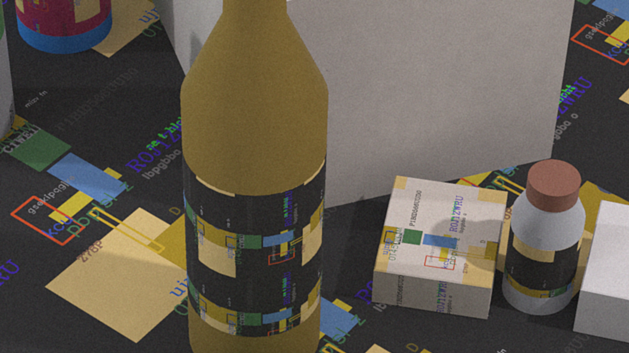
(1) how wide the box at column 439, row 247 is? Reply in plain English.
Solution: 6.9 cm or so.
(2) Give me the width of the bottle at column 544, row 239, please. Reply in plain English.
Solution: It's about 4.1 cm across.
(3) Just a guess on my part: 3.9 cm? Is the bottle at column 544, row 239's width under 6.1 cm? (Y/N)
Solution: Y.
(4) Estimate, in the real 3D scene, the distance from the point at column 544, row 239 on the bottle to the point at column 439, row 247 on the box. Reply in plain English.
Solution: About 7.1 cm apart.
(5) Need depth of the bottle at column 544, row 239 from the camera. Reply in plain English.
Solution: 111 cm from the camera.
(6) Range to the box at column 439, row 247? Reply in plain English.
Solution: Maybe 115.1 cm.
